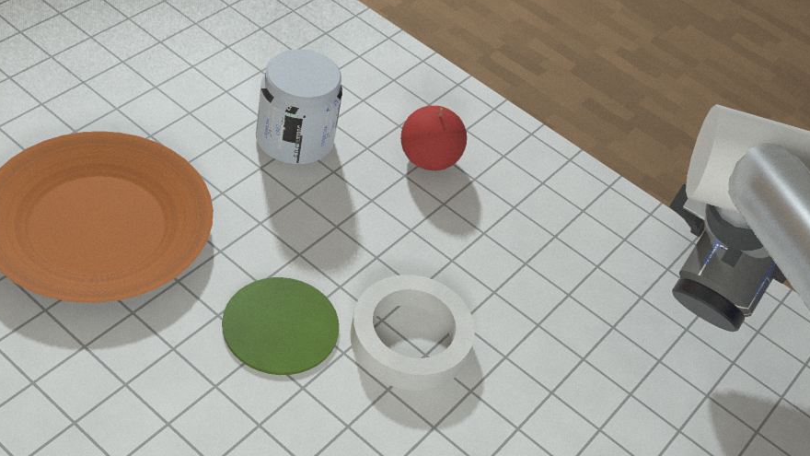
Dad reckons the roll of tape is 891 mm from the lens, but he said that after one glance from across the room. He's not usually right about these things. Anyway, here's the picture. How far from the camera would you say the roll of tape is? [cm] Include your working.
Physical size ~ 10.7 cm
Edge pixels: (354, 313), (468, 351)
Size in pixels = sqrt((468 - 354)**2 + (351 - 313)**2) = 120 px
Focal length ~ 1170 px
Distance from the camera = focal length * physical size / size in pixels = 1170 * 10.7 / 120 = 104.3 cm
